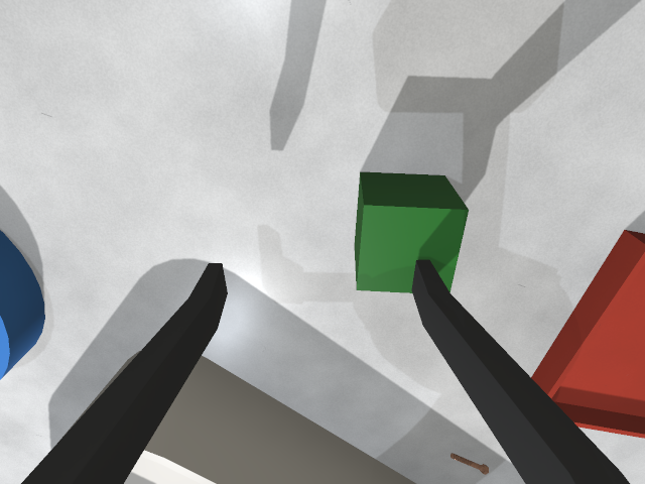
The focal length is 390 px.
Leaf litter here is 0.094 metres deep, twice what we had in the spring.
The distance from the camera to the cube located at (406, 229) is 0.128 metres.
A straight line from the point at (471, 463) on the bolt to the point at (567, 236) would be 0.152 metres long.
